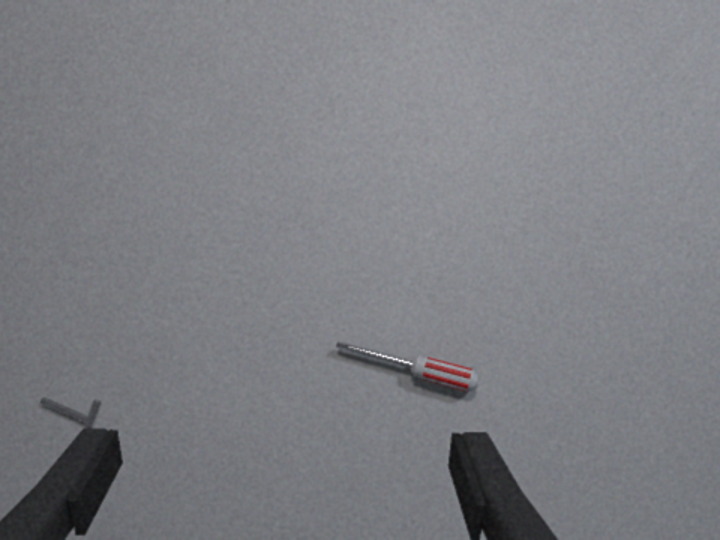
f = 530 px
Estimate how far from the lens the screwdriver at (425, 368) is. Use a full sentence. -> Measured from the camera, the screwdriver at (425, 368) is 41.3 cm away.
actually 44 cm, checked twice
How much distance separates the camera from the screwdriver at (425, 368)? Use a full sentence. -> Seen from the camera, the screwdriver at (425, 368) lies at a depth of 44 cm.
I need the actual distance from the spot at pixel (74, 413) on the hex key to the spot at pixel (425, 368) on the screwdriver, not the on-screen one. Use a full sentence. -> Measured in 3D, the distance from the spot at pixel (74, 413) on the hex key to the spot at pixel (425, 368) on the screwdriver is 34.4 cm.
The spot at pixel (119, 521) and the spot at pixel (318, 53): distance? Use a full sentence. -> The 3D distance between the spot at pixel (119, 521) and the spot at pixel (318, 53) comes to 49.3 cm.
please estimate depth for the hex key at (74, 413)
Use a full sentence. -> The camera sees the hex key at (74, 413) at a depth of 49.9 cm.
